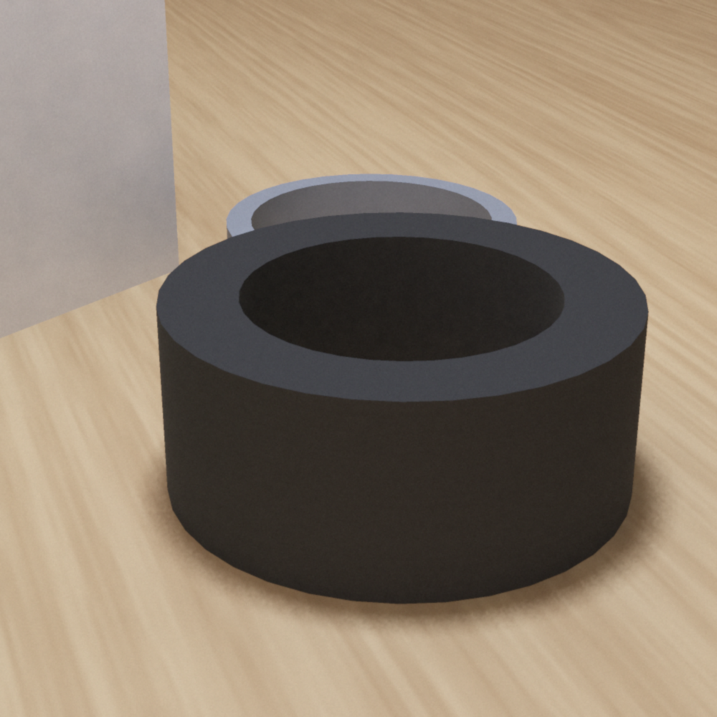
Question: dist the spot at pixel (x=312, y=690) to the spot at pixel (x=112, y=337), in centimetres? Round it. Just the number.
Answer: 18

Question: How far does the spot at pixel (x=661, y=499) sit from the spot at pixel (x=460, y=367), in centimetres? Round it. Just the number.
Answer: 8

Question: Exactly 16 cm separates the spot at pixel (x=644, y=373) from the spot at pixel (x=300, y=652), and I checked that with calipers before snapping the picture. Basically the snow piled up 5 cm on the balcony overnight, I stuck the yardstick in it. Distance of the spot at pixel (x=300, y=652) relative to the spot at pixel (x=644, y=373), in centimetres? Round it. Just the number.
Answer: 16

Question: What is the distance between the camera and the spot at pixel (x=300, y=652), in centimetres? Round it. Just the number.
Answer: 29

